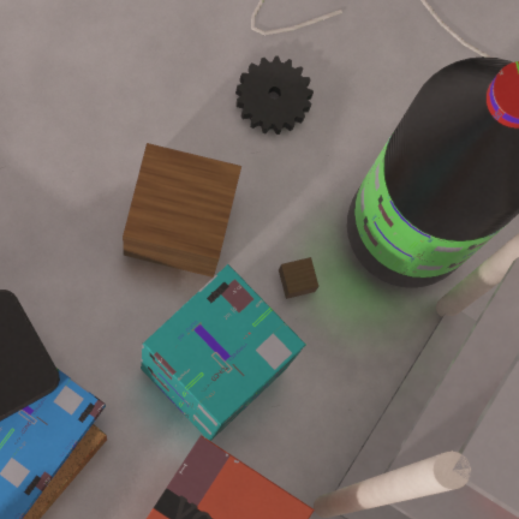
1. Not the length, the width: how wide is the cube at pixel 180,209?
6.5 cm.
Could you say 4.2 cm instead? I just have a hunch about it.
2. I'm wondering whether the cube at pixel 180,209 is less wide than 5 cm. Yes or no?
No.
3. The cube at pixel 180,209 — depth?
99.8 cm.
